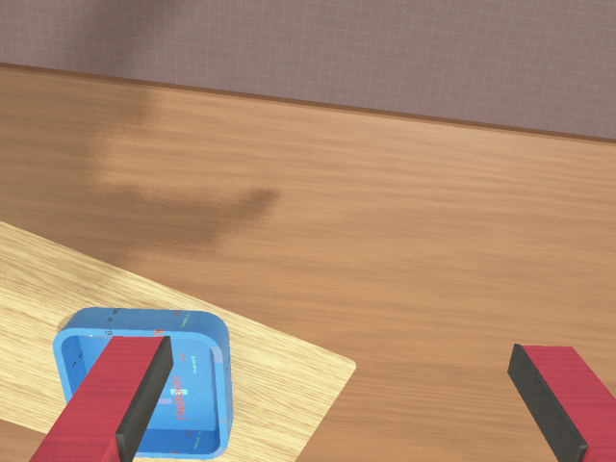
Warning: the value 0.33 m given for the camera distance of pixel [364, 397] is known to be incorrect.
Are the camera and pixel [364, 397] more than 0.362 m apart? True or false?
True

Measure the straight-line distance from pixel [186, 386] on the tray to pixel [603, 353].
From pixel [186, 386] on the tray to pixel [603, 353] it is 0.407 m.

